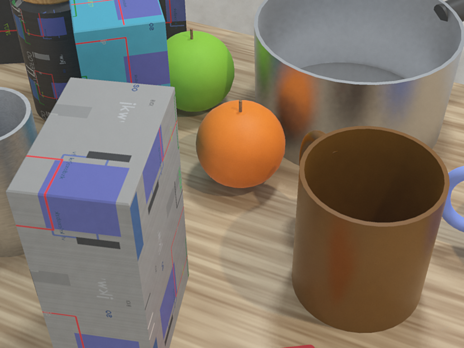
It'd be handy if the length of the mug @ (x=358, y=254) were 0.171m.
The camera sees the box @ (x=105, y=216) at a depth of 0.351m.
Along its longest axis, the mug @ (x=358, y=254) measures 0.137m.
